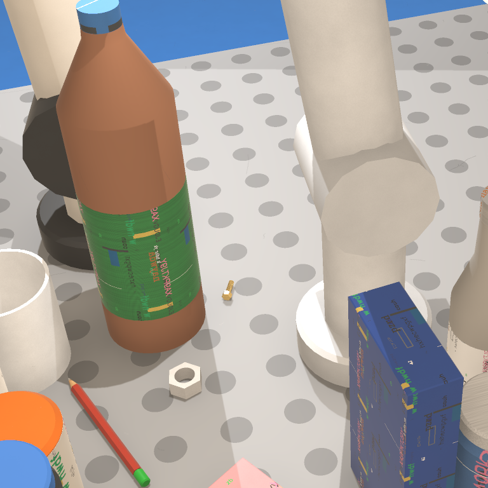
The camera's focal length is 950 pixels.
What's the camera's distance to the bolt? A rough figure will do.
35 in
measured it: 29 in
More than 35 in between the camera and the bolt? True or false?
False
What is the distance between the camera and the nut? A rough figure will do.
26 in
